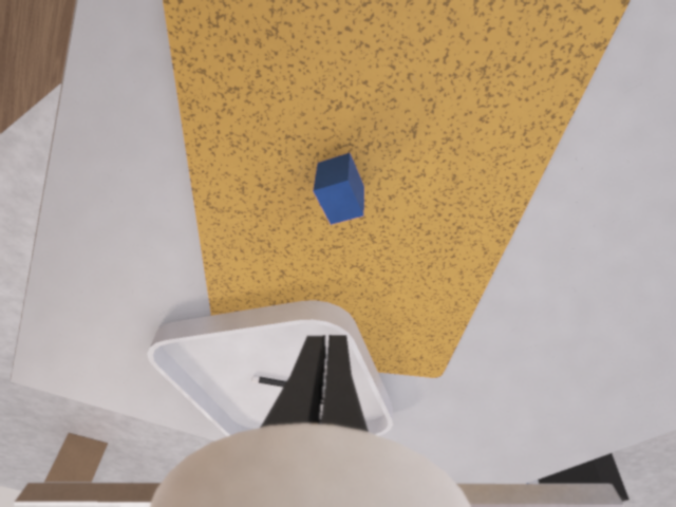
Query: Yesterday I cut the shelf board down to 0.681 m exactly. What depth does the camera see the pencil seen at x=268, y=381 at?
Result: about 0.626 m
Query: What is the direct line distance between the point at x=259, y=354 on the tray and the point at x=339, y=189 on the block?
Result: about 0.318 m
